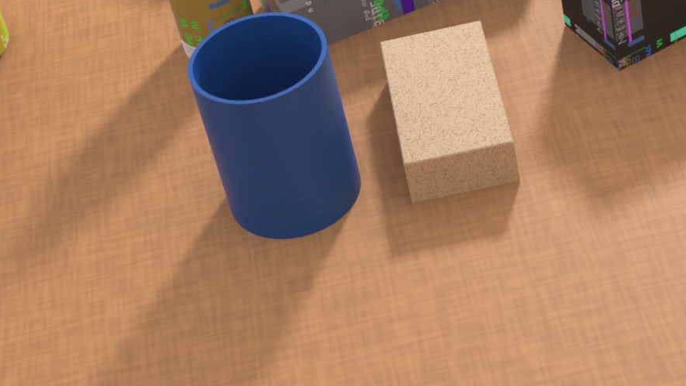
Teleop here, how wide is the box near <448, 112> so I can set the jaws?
About 0.067 m
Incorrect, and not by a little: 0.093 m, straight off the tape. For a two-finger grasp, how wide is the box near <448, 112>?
0.093 m
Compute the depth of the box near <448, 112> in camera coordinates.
About 1.541 m
